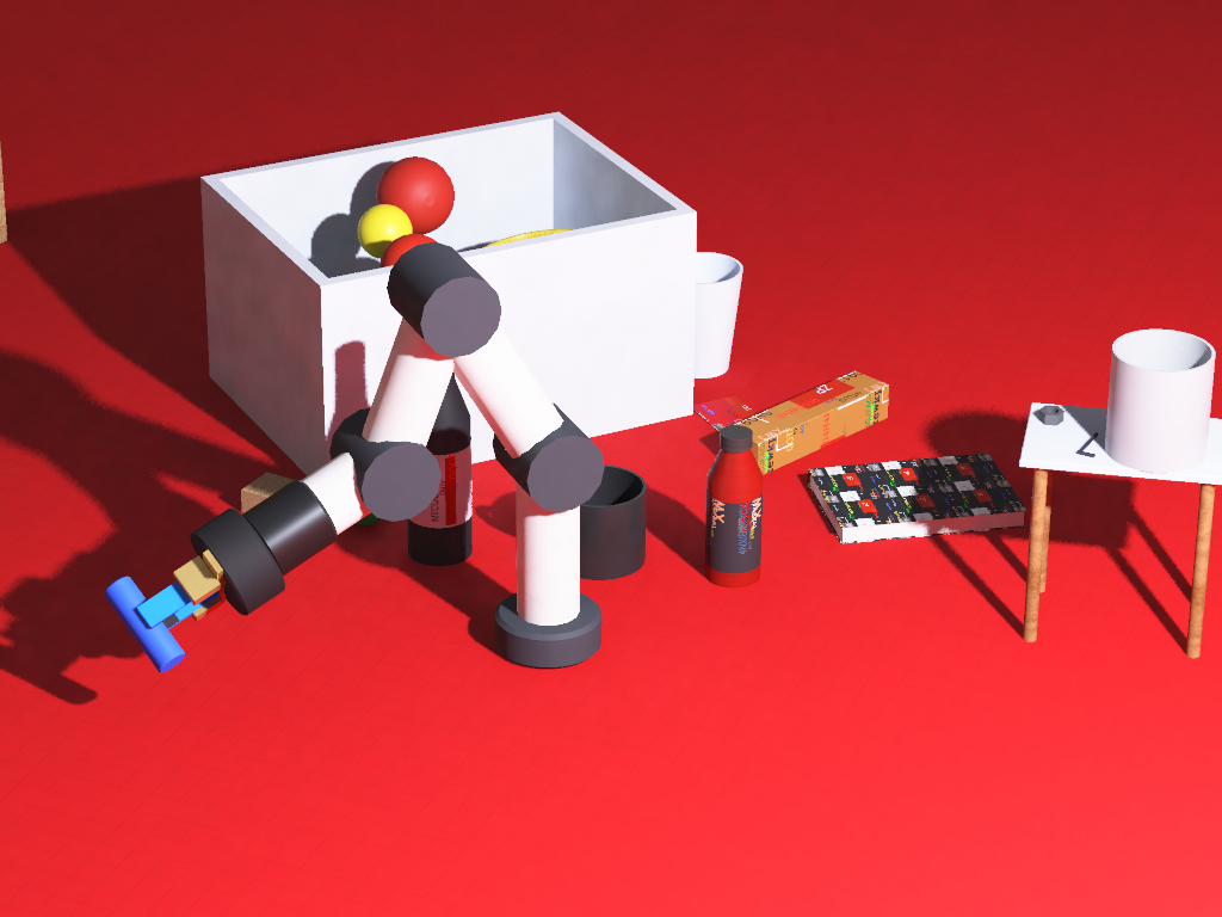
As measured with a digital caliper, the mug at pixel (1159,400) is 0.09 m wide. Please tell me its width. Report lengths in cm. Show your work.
Physical size = 9.0 cm (as stated)
There's nothing to calculate: the width is 9.0 cm.
